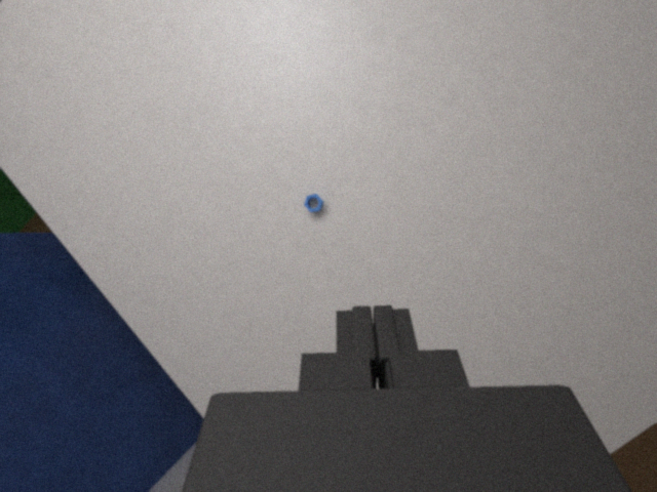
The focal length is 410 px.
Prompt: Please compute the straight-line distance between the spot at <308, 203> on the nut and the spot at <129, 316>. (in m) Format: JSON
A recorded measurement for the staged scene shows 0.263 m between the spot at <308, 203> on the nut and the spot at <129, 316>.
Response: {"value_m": 0.263}

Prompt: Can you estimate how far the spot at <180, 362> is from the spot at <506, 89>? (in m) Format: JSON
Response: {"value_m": 0.471}

